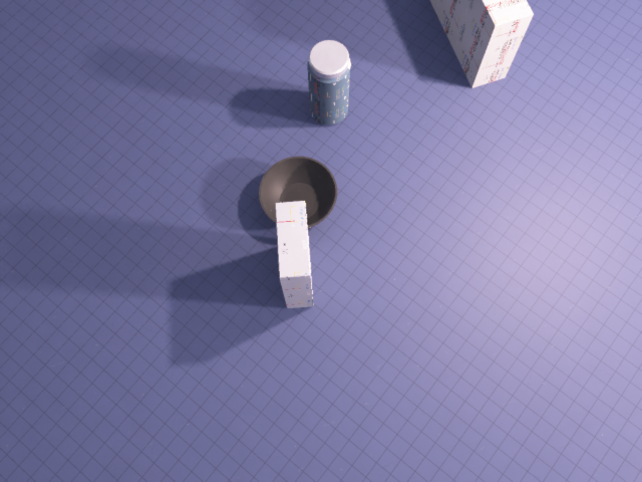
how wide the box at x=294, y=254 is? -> around 3.9 centimeters
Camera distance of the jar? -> around 97.1 centimeters
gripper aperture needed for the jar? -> around 5.9 centimeters
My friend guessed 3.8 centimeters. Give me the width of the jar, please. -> around 5.9 centimeters
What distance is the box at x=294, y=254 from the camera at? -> around 84.8 centimeters
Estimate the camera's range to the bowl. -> around 105.9 centimeters
